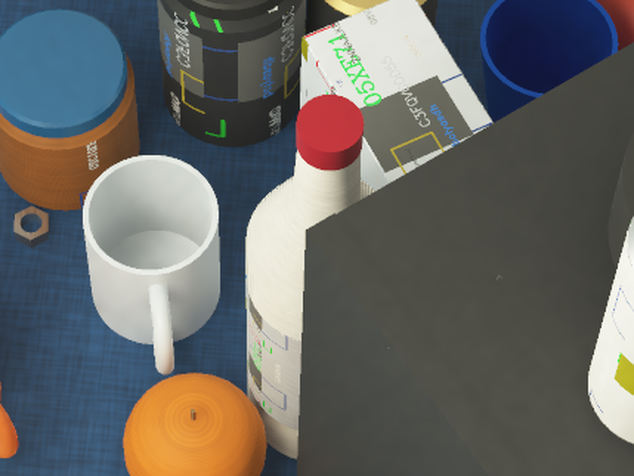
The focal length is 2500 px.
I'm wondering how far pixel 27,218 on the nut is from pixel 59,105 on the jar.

0.1 m

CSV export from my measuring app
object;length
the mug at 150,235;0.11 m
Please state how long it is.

0.11 m

